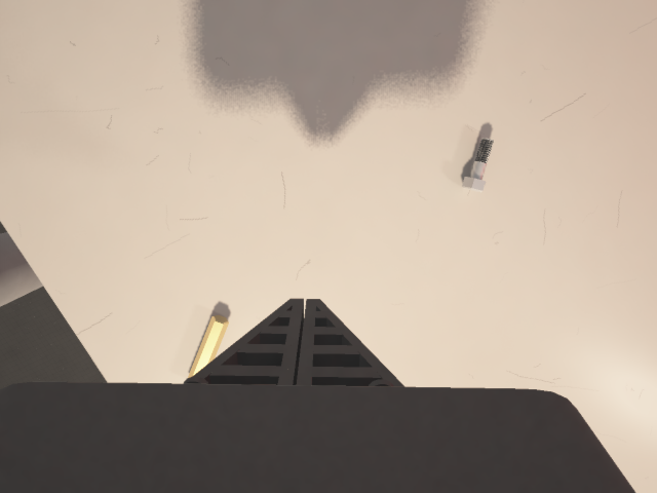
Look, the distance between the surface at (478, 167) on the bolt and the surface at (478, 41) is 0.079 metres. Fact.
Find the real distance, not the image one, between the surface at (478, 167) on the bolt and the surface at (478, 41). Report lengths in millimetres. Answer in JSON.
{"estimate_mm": 79}
